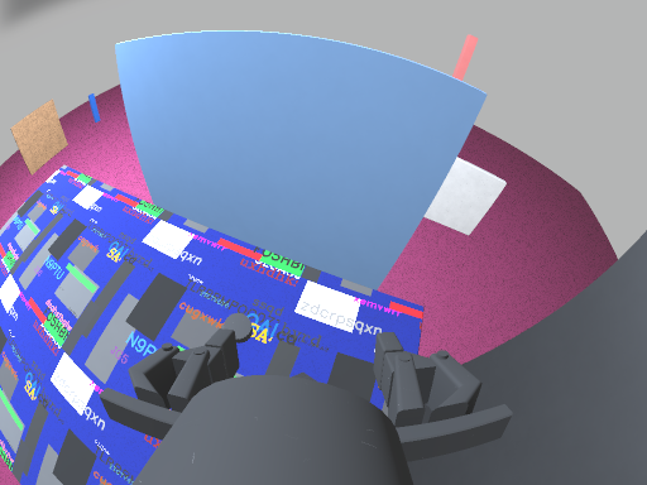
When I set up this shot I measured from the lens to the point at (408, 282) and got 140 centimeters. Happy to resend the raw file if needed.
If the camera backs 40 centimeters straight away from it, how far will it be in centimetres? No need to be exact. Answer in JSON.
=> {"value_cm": 180}
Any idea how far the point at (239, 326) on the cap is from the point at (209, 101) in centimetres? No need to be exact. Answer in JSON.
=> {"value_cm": 64}
